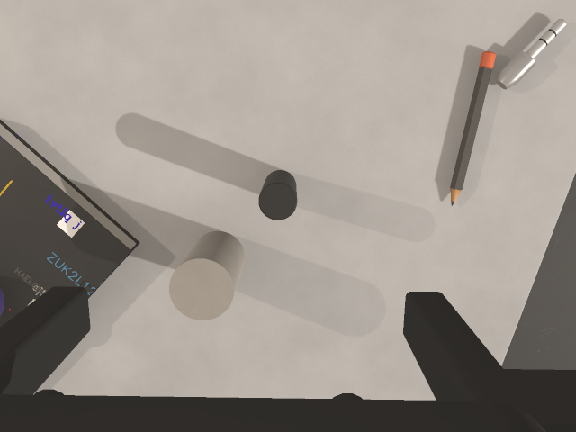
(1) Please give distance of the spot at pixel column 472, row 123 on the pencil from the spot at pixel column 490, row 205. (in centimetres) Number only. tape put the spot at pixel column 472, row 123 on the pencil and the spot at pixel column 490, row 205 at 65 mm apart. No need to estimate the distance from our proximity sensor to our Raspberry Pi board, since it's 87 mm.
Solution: 6.5
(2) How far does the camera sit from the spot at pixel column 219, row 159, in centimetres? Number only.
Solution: 36.2
